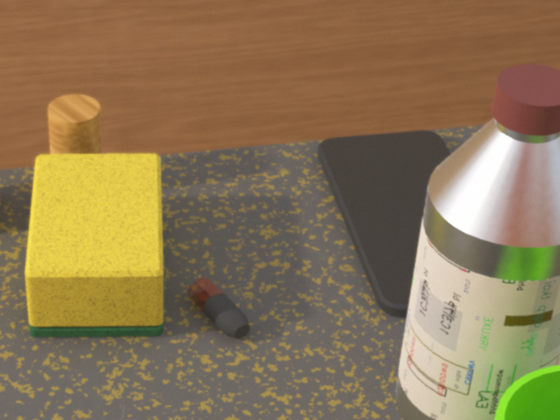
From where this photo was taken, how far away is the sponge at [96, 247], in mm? Depth: 657 mm.
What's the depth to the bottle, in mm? About 539 mm from the camera.
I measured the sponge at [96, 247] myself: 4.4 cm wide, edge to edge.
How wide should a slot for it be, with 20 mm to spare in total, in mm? That comes to 64 mm.
